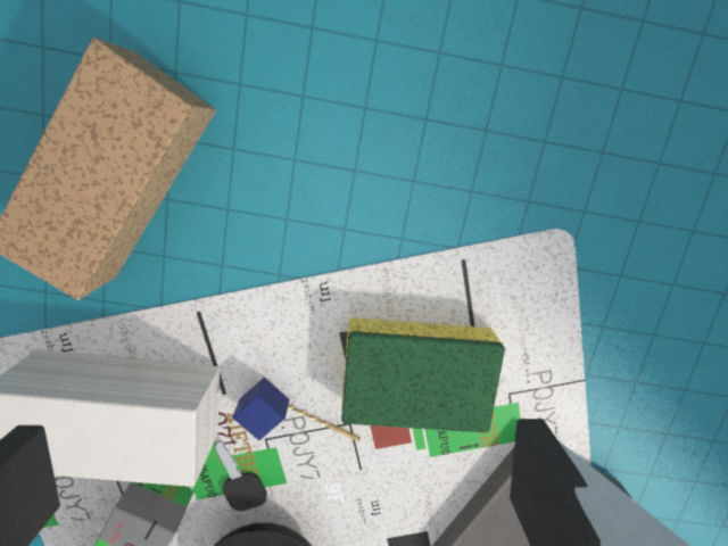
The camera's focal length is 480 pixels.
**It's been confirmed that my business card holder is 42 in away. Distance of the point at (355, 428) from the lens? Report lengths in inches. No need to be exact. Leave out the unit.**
13

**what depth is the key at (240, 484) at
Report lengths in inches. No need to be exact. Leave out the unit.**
13

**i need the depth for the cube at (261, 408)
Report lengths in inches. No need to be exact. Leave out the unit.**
11

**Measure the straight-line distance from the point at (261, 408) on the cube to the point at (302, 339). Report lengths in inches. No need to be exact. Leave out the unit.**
2

